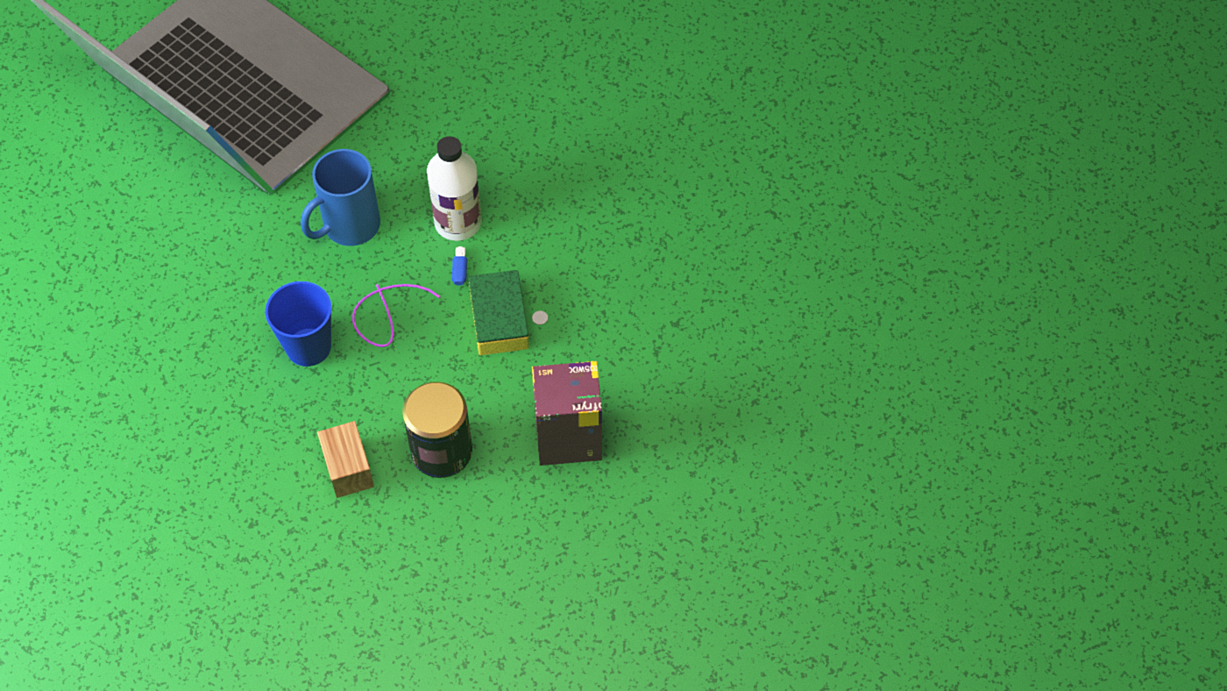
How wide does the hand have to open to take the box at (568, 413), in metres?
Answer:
about 0.07 m
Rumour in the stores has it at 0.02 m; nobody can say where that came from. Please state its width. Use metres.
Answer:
about 0.07 m
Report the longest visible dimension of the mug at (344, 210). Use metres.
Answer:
about 0.12 m
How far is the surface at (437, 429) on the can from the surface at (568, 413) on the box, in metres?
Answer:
about 0.15 m
